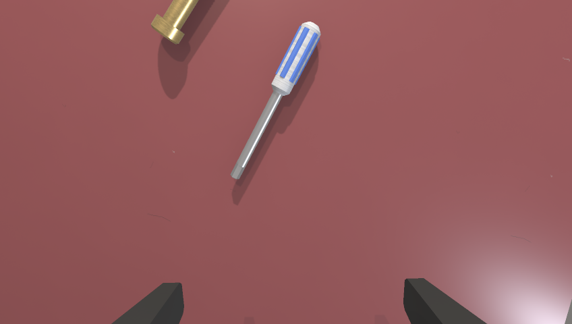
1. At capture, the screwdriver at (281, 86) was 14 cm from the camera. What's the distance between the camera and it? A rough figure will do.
14 cm.
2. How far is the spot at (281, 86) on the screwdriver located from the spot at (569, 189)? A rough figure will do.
16 cm.
